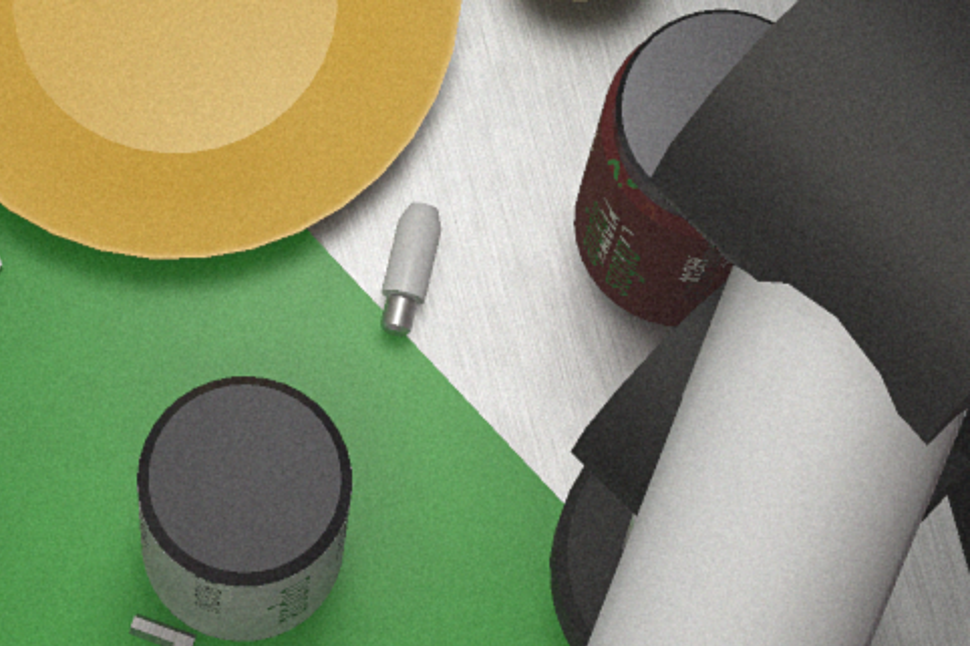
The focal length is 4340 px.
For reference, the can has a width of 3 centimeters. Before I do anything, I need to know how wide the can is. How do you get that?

Actual span = 3.0 cm (your figure)
Answer: 3.0 cm
